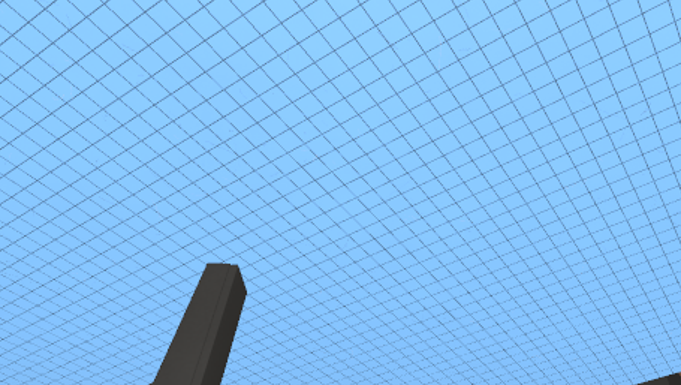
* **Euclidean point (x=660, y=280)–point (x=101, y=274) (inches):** 12
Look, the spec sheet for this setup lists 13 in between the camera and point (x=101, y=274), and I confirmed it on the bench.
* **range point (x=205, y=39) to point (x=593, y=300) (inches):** 10
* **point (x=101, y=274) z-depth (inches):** 13
